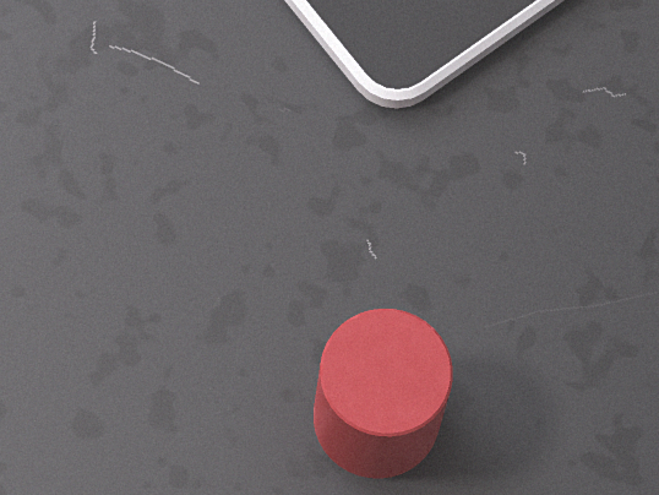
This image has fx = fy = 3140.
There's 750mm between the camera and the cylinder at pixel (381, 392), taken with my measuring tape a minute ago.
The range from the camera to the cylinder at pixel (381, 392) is 750mm.
